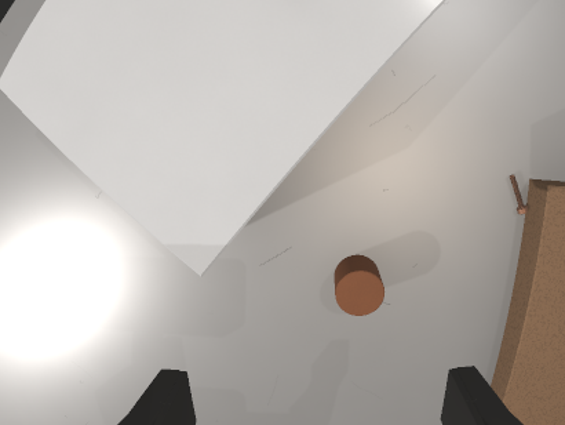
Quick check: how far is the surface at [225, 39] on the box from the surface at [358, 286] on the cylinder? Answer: Approximately 11.6 centimetres
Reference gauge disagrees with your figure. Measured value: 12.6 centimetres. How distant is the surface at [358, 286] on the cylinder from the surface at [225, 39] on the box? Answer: 12.6 centimetres
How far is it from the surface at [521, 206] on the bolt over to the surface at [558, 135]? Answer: Approximately 4.6 centimetres
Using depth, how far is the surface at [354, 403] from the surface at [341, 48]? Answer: Approximately 20.6 centimetres
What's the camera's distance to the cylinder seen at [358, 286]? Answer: Approximately 19.5 centimetres
